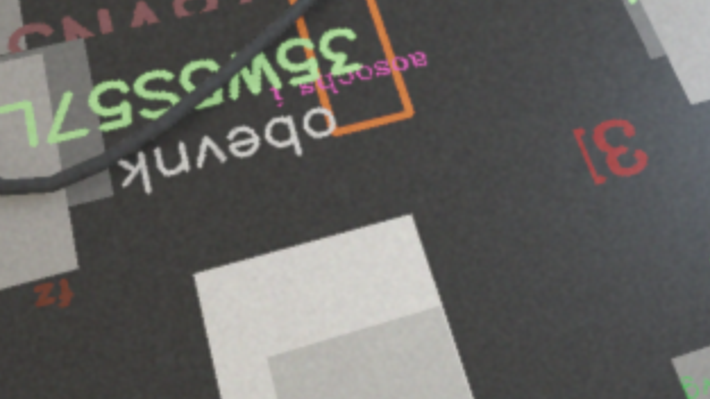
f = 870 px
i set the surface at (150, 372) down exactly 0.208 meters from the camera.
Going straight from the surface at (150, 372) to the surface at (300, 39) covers 0.097 meters.
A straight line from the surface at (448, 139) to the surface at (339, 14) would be 0.05 meters long.
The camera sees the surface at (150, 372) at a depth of 0.208 meters.
